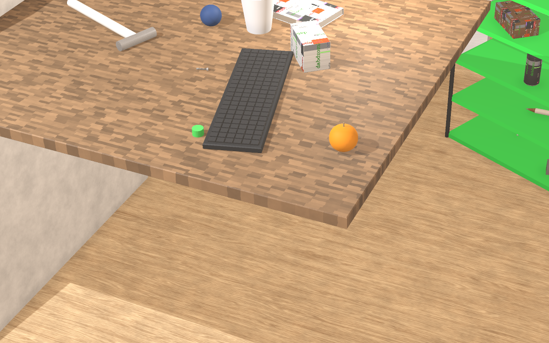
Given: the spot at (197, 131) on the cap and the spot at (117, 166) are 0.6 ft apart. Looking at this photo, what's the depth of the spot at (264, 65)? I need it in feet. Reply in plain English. The depth of the spot at (264, 65) is 7.9 ft.
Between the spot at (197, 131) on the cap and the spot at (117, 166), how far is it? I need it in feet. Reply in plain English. As the crow flies, the spot at (197, 131) on the cap to the spot at (117, 166) is 0.6 ft.
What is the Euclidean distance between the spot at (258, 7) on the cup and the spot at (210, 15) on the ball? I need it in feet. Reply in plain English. A string stretched from the spot at (258, 7) on the cup to the spot at (210, 15) on the ball would measure 0.4 ft.
